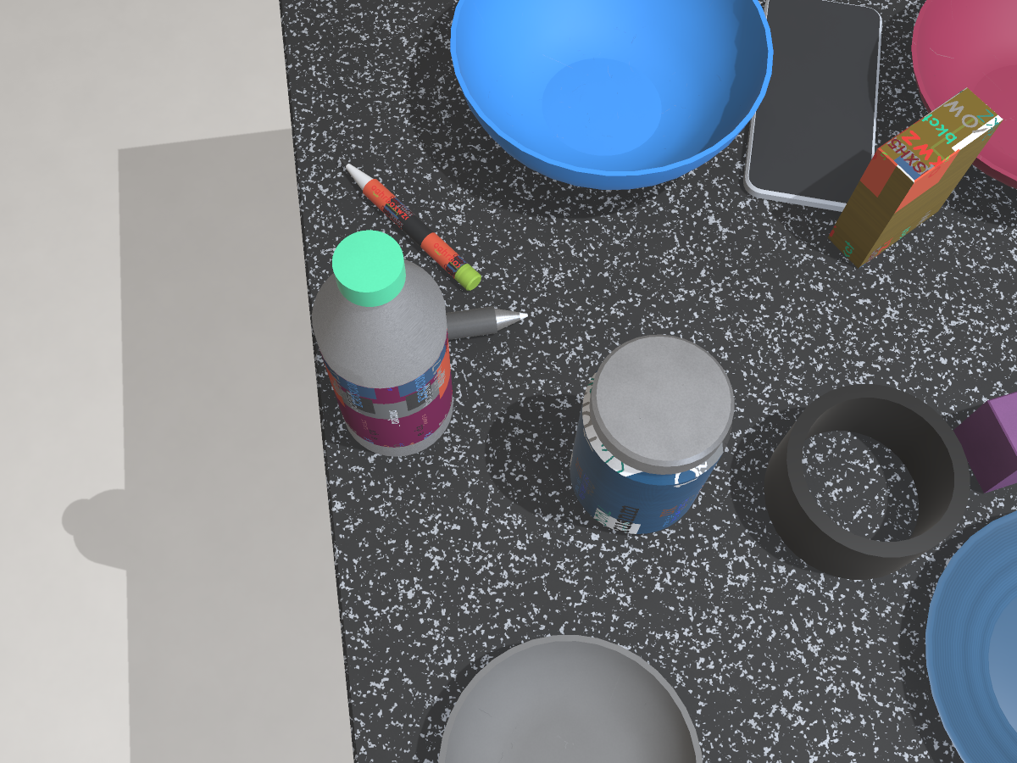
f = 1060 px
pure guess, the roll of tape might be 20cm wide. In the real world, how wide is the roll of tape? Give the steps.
Depth: about 54.7 cm
Edges: (795, 553), (935, 412)
Size in pixels = sqrt((935 - 795)^2 + (553 - 412)^2) = 199 px
Physical size = depth * size in pixels / focal length = 54.7 * 199 / 1060 = 10.3 cm
